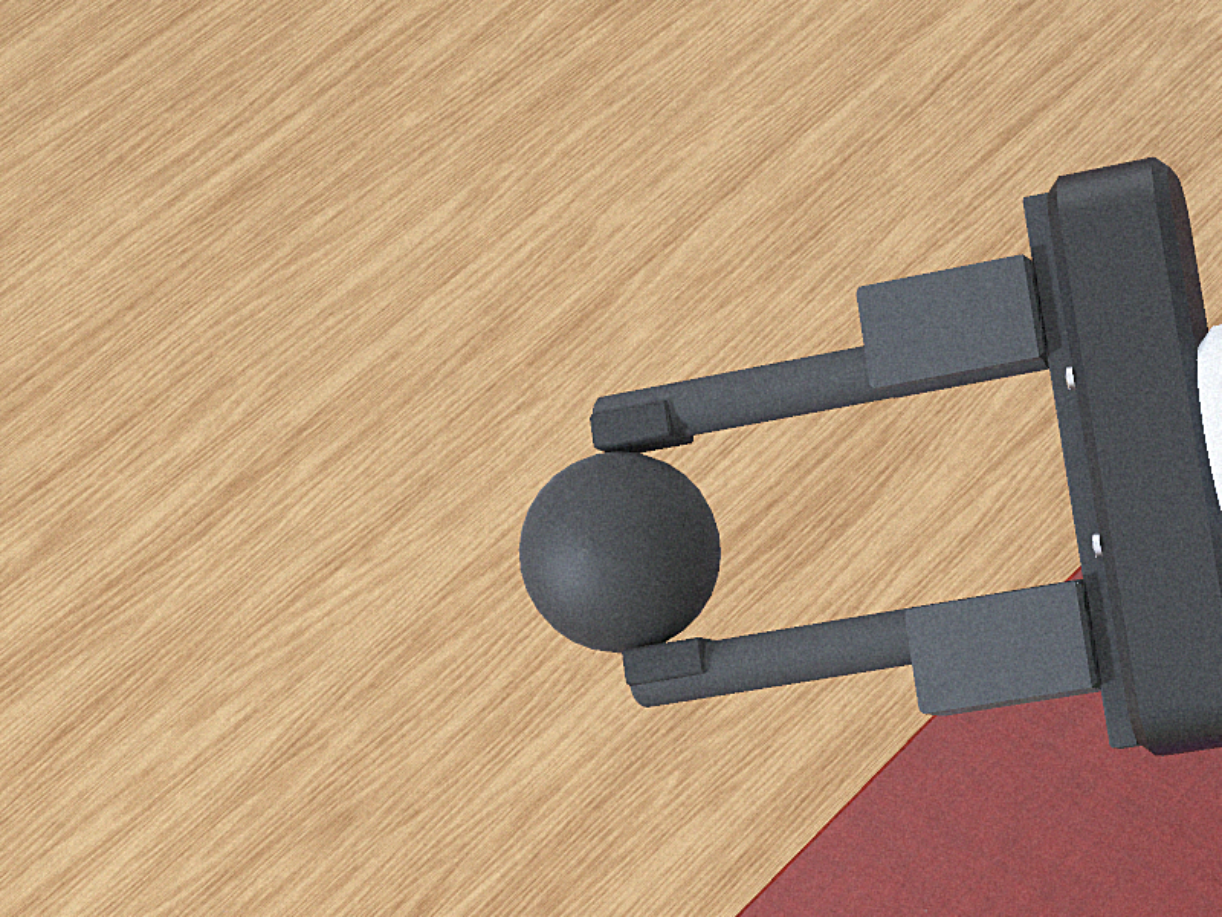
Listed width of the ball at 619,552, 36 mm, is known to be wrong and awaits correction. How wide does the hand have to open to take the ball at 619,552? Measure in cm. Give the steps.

Depth ≈ 67.1 cm
Opposite edges: (523, 575), (716, 526)
Apparent size = √((716 - 523)² + (575 - 526)²) = 199 px
Focal length ≈ 3210 px
Actual size = depth × apparent size / focal length = 67.1 × 199 / 3210 = 4.2 cm
